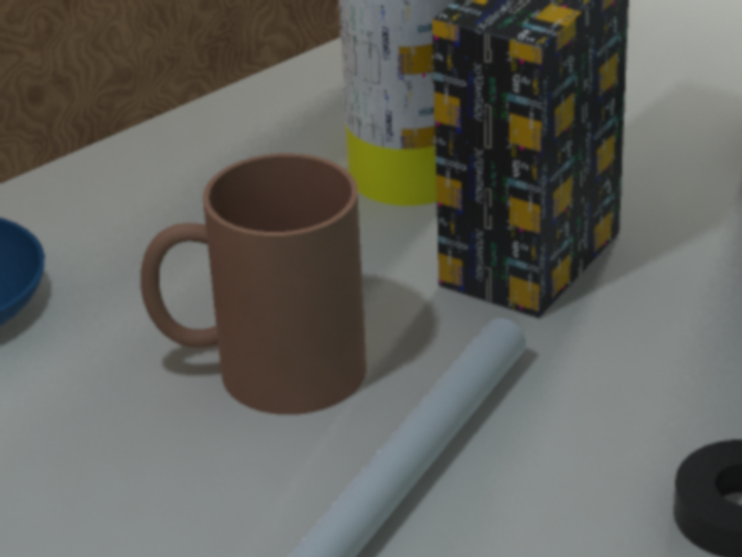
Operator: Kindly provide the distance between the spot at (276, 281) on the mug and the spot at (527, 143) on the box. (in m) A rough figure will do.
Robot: roughly 0.16 metres
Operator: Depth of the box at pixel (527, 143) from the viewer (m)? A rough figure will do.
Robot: roughly 1.11 metres
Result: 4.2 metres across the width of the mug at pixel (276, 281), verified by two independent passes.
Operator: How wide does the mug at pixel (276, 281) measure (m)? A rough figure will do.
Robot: That 4.2 metres doesn't fit this picture. I'd estimate 0.11 metres.
